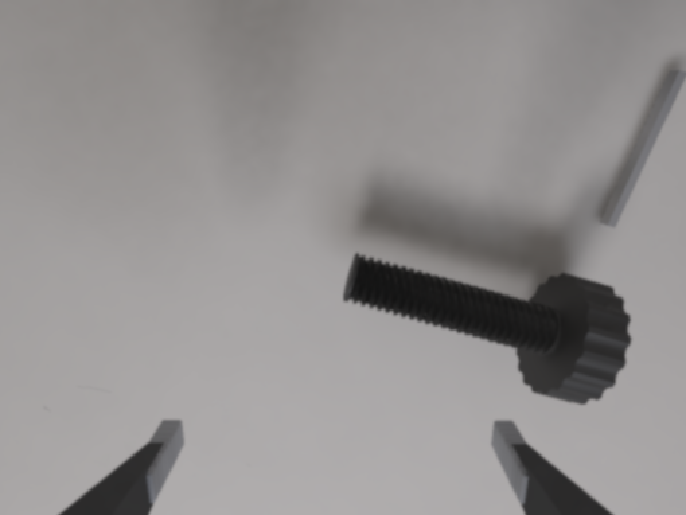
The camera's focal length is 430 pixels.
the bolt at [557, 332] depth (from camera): 159 mm
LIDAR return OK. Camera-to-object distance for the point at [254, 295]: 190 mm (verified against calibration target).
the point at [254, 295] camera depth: 190 mm
